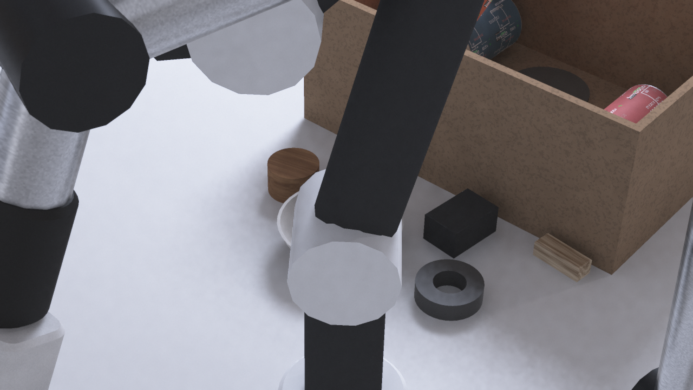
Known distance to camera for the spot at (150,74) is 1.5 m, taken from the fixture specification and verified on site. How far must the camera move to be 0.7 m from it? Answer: Going by the figure you gave, it's 0.8 m.
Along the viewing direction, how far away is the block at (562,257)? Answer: The scene depth at the block at (562,257) is 1.226 m.
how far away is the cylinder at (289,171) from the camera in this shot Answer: The cylinder at (289,171) has a depth from the camera of 1.301 m.
